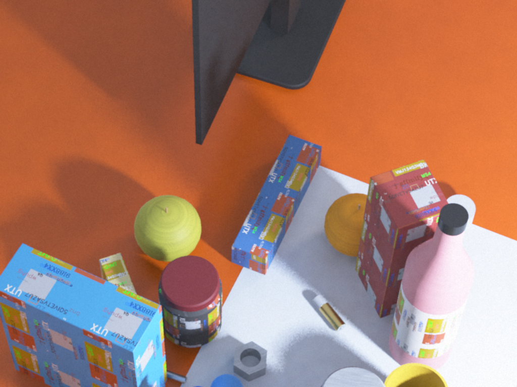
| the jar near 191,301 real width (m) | 0.07 |
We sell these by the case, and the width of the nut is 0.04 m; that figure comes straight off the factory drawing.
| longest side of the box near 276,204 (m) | 0.2 |
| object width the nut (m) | 0.04 |
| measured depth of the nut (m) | 1.8 |
